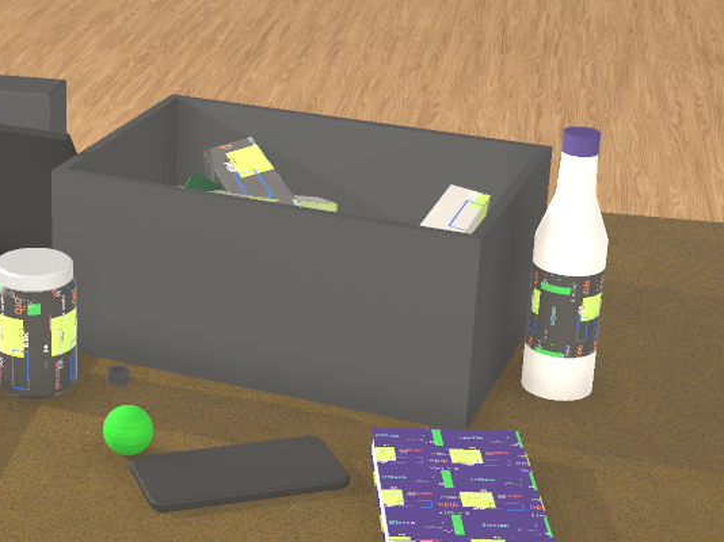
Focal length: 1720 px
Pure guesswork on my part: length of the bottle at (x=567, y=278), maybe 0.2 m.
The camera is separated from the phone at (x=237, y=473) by 1.33 m.
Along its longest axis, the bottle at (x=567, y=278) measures 0.24 m.
